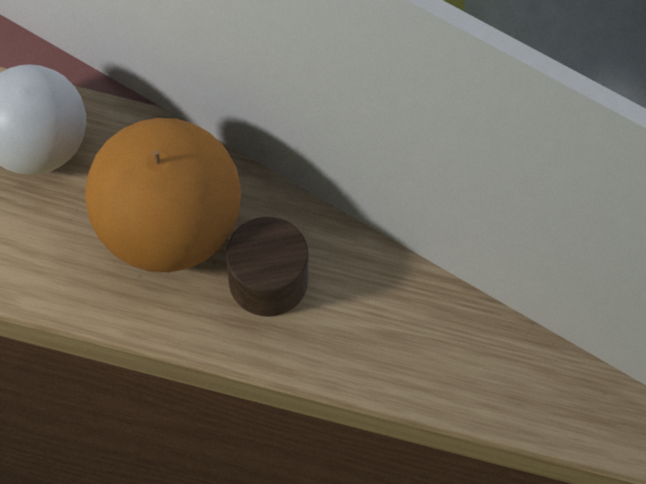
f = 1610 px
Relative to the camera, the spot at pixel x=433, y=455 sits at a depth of 66.2 in.
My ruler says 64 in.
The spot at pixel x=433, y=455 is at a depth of 64 in.
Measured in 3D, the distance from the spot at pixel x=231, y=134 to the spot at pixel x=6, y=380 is 35.6 in.
